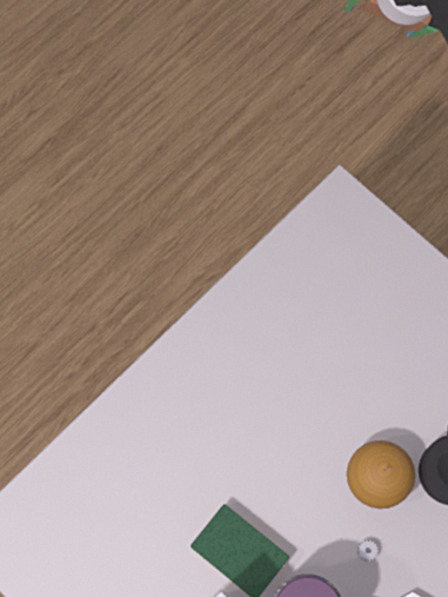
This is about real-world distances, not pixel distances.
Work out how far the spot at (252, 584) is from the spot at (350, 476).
Roughly 6.9 inches.

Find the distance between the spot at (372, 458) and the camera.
Roughly 41.1 inches.

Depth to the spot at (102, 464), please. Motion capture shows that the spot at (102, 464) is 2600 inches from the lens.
That 2600 inches doesn't fit this picture. I'd estimate 44.4 inches.

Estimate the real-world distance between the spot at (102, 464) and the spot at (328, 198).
Roughly 18.3 inches.

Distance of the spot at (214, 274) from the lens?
Roughly 73.3 inches.

